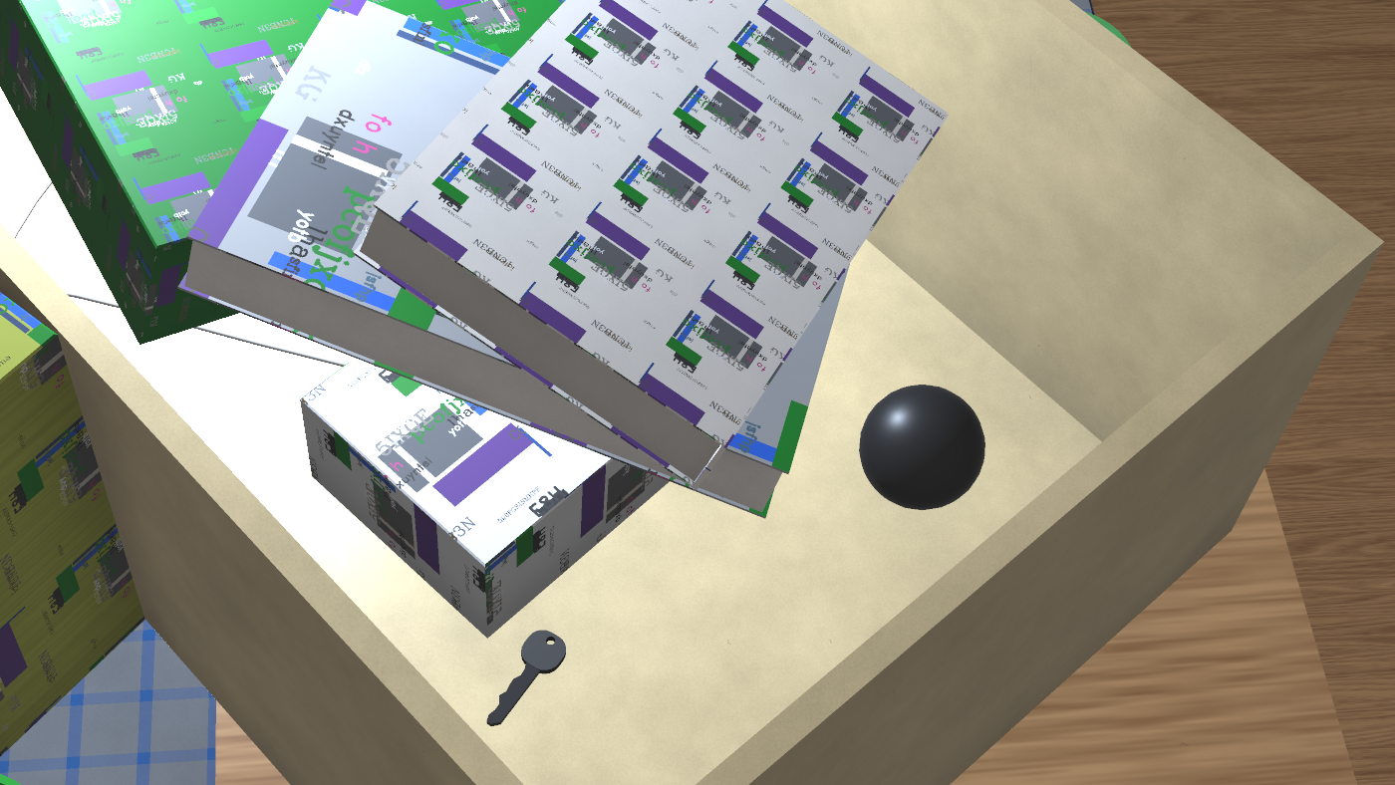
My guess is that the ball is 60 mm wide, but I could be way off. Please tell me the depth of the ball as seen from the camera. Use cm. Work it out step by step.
Physical span ≈ 5.6 cm
Endpoints: (859, 447), (984, 447)
Span in the image = 984 − 859 = 125 px
Focal length ≈ 2220 px
Depth = focal length × physical span / span in the image = 2220 × 5.6 / 125 = 99.5 cm
